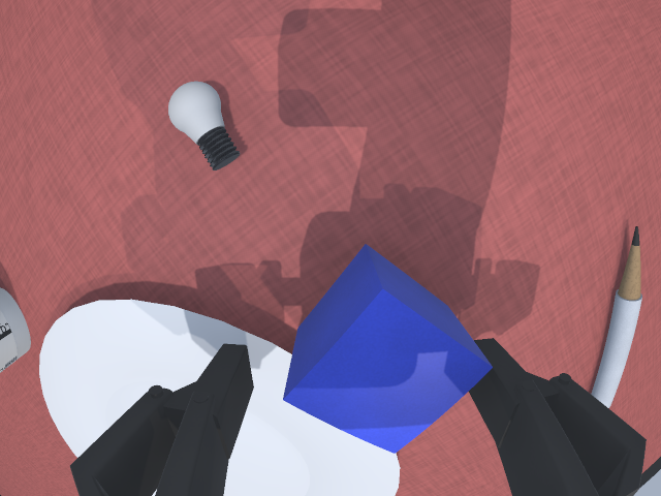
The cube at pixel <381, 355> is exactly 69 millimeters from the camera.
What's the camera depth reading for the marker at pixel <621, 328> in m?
0.099

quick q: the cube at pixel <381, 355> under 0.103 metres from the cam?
yes

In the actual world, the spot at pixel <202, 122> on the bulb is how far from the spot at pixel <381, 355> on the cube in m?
0.077

